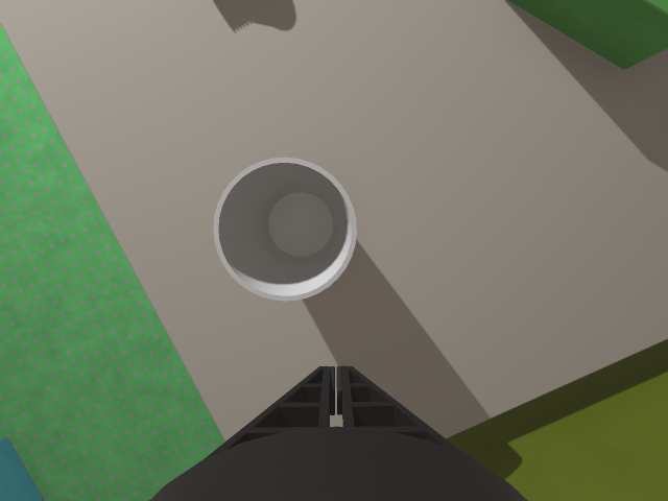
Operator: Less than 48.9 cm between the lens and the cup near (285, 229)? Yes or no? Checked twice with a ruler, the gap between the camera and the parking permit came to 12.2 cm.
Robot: yes
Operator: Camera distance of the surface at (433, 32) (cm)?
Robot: 32.1 cm
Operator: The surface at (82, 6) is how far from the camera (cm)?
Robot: 32.2 cm
